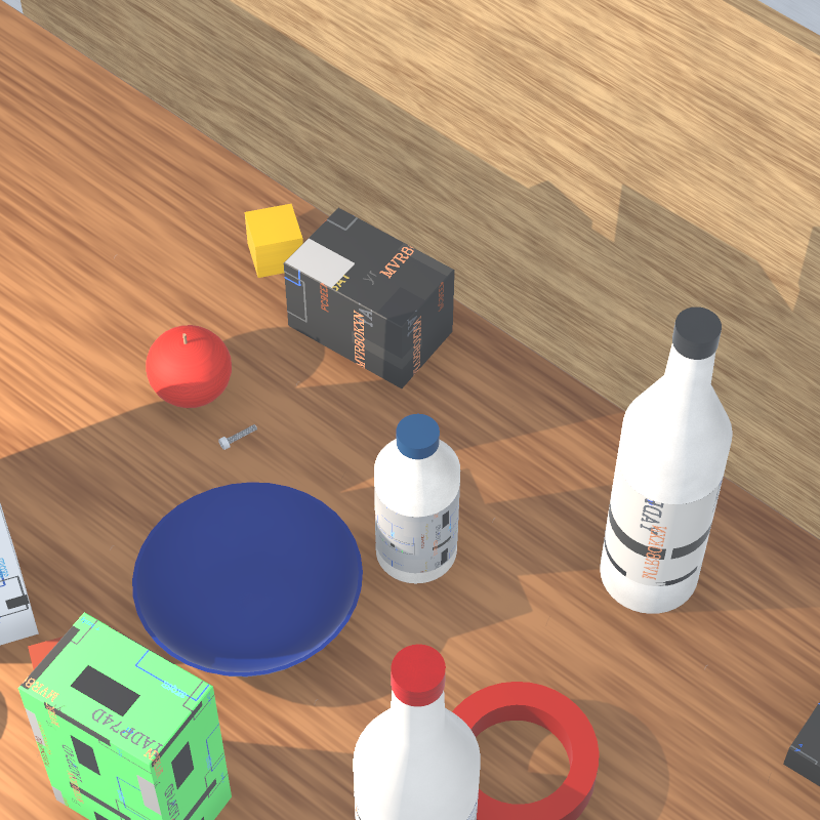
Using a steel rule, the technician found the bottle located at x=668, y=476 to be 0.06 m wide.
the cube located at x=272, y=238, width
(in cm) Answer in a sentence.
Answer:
The span of the cube located at x=272, y=238 from edge to edge is 4 cm.
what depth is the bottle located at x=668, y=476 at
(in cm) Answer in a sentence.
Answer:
Seen from the camera, the bottle located at x=668, y=476 lies at a depth of 106 cm.
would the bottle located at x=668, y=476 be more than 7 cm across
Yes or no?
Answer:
No.
